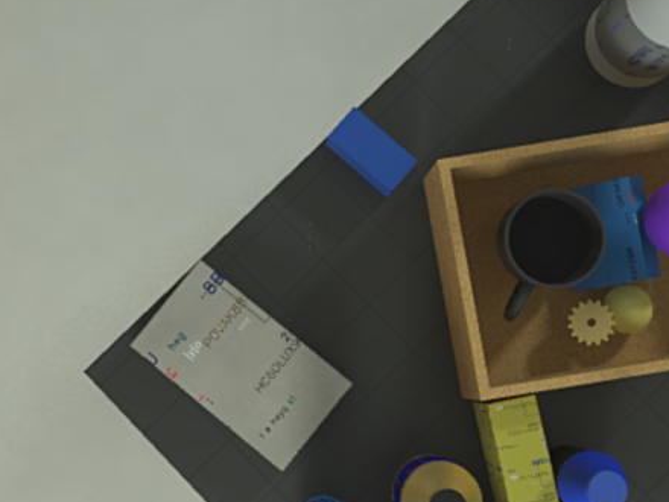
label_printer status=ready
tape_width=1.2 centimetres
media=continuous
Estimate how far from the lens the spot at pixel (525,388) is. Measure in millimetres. I'd say 1156 mm.
